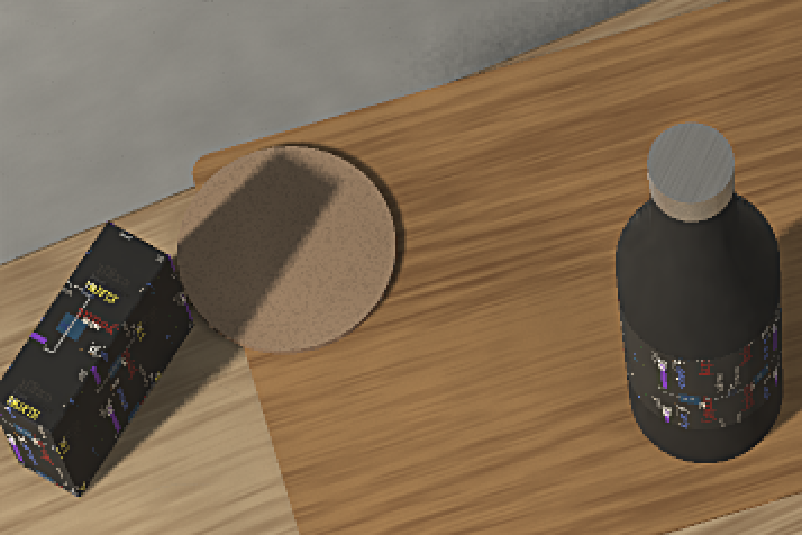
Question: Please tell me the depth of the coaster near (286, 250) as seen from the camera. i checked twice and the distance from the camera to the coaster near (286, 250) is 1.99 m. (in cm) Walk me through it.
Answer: Distance ≈ 199.0 cm (from the question)
No estimate is needed, so the answer is 199.0 cm.
